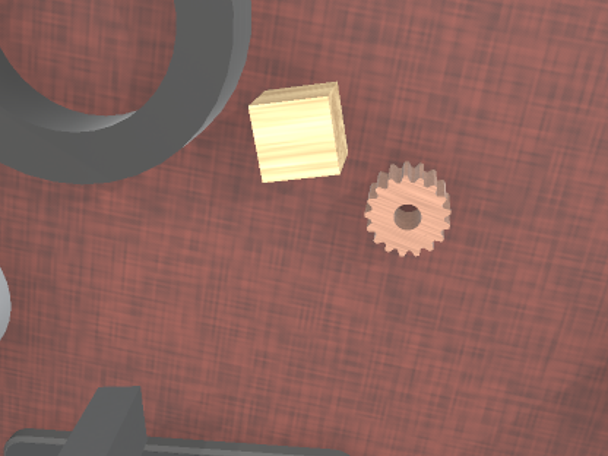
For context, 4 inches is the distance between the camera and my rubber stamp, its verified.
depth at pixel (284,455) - 11.6 inches
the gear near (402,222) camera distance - 9.6 inches
